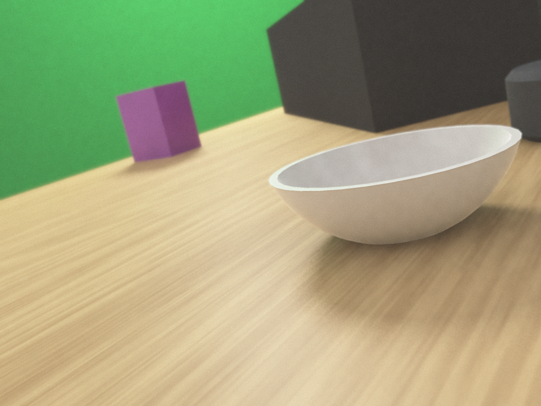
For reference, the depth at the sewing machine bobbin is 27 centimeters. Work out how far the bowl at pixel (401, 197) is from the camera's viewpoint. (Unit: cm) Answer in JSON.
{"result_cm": 15.6}

